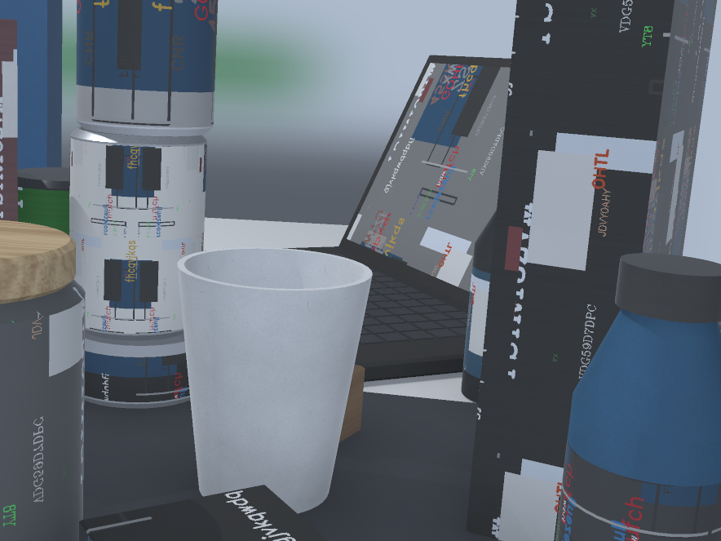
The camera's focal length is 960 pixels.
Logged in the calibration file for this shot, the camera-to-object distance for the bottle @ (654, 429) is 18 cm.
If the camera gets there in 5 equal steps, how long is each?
3.6 cm
